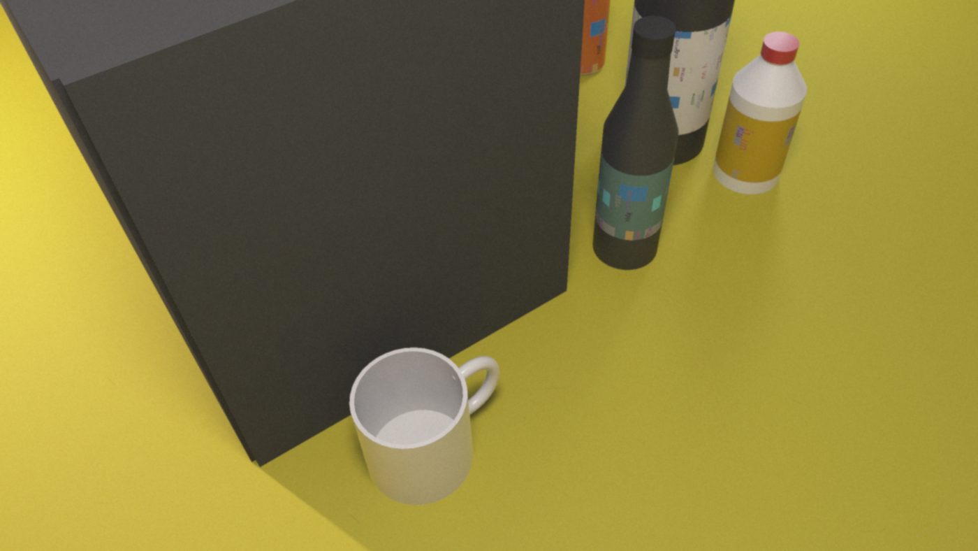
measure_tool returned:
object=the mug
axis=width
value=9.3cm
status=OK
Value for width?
9.3cm
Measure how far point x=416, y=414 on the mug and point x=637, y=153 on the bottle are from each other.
27.8cm
